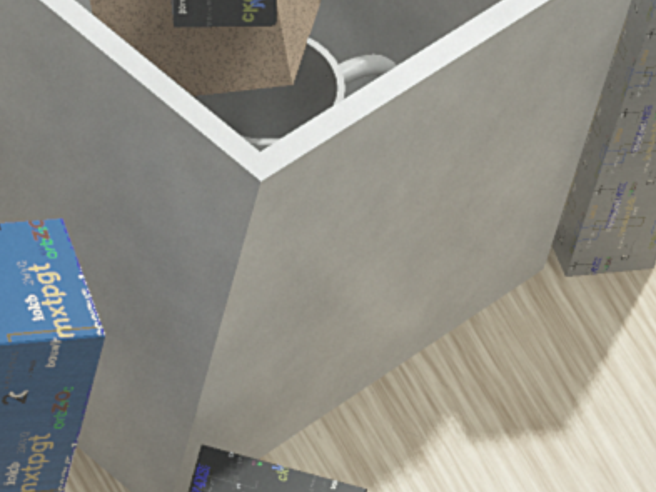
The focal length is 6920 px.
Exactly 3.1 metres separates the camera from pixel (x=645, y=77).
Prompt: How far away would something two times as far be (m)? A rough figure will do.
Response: 6.2 metres

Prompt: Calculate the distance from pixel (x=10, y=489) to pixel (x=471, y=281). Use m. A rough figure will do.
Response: 0.3 metres

